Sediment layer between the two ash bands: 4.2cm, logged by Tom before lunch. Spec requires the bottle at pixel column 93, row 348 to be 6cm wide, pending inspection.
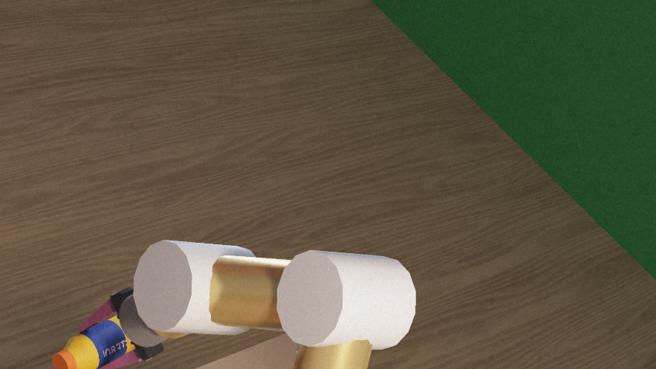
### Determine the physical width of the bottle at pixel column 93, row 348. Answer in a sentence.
My estimate is 5cm.

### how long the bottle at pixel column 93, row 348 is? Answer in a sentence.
I make the bottle at pixel column 93, row 348 about 10cm.

